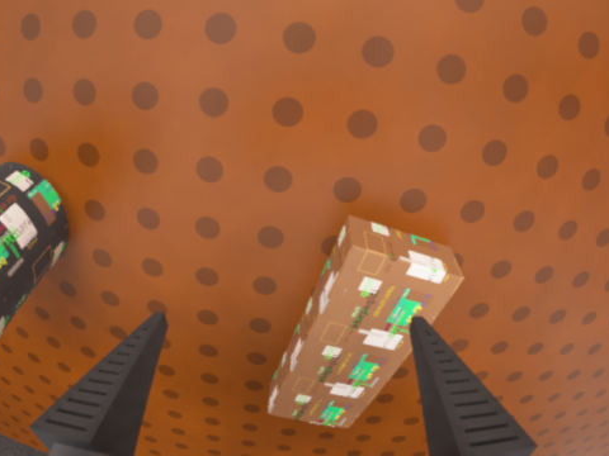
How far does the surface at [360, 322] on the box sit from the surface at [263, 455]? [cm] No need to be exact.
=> 23 cm
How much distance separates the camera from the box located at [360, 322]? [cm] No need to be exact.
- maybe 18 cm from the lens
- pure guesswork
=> 19 cm
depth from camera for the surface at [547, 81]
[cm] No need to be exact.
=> 15 cm
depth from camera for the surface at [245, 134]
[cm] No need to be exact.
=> 17 cm
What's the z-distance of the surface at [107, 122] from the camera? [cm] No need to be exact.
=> 17 cm
